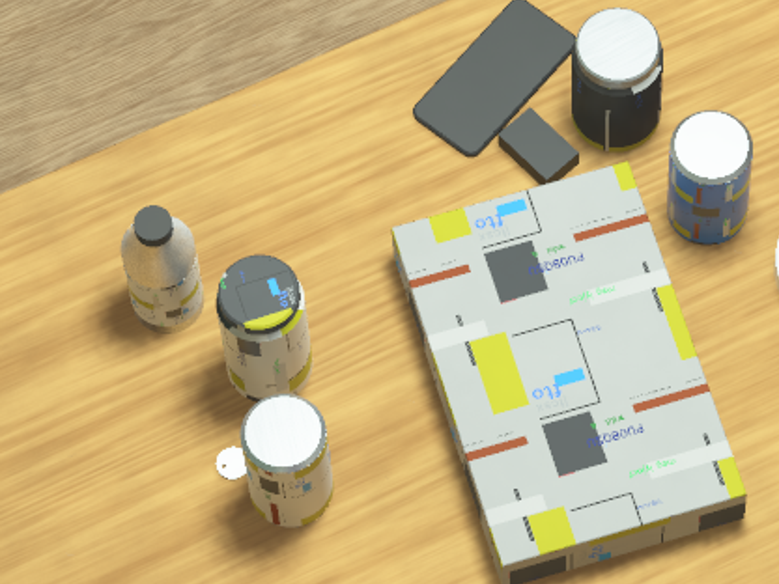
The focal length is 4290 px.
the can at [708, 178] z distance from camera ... 3.37 metres
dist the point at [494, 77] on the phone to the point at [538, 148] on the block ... 0.08 metres
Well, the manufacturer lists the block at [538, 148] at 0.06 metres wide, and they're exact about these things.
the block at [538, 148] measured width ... 0.06 metres
